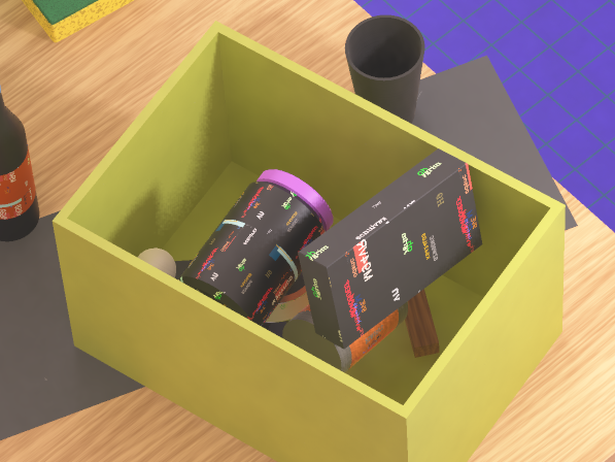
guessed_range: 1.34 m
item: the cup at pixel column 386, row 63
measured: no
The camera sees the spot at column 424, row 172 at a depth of 3.62 m.
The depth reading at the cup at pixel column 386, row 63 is 3.91 m.
